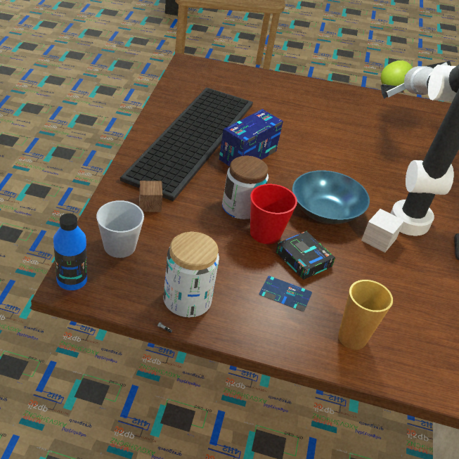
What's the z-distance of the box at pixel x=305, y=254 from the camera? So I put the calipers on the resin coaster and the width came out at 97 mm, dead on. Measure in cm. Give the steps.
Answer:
Real size ≈ 8.8 cm
Edges: (289, 238), (321, 270)
Size in pixels = √((321 − 289)² + (270 − 238)²) = 45 px
Focal length ≈ 650 px
Depth = focal length × real size ÷ size in pixels = 650 × 8.8 ÷ 45 = 127.1 cm
